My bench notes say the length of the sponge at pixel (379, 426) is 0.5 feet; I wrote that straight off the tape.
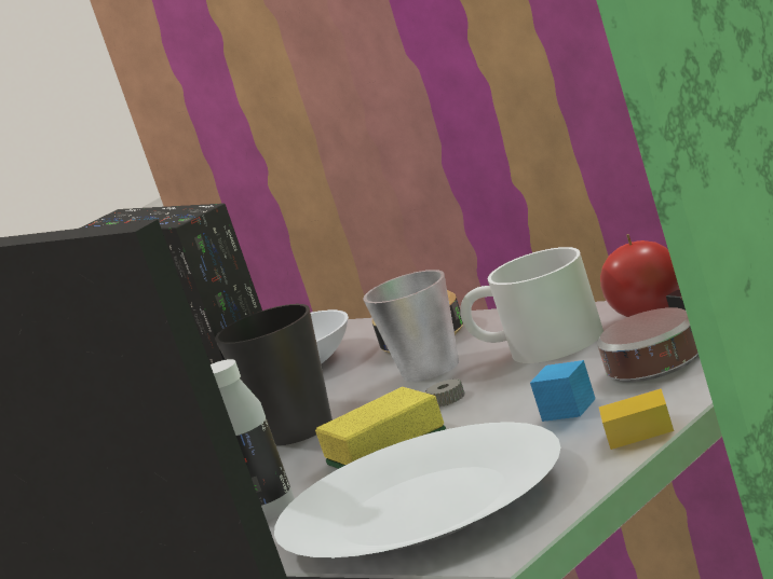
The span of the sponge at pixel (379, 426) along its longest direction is 0.5 feet.
